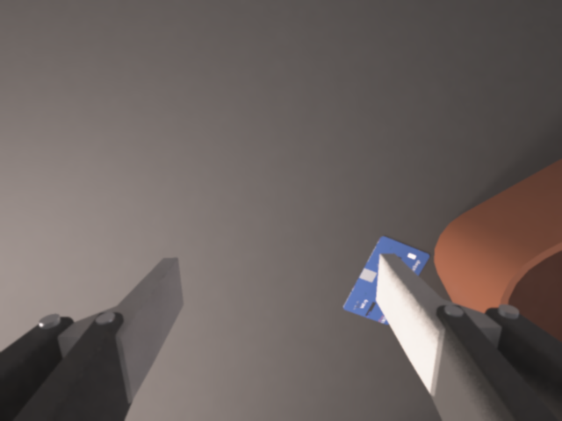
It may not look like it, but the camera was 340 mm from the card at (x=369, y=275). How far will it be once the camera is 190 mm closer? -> That would be 150 mm.
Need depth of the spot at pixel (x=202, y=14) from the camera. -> 264 mm.
